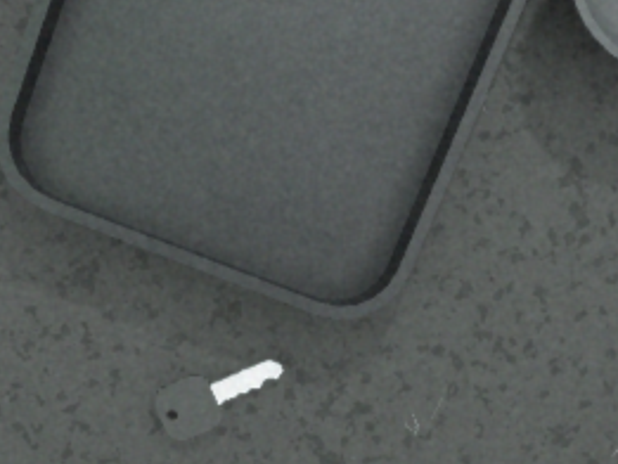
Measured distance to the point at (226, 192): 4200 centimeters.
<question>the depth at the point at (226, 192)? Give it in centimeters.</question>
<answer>That 4200 centimeters doesn't fit this picture. I'd estimate 22 centimeters.</answer>
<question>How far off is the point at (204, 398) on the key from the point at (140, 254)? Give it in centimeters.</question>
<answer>About 5.8 centimeters, straight-line.</answer>
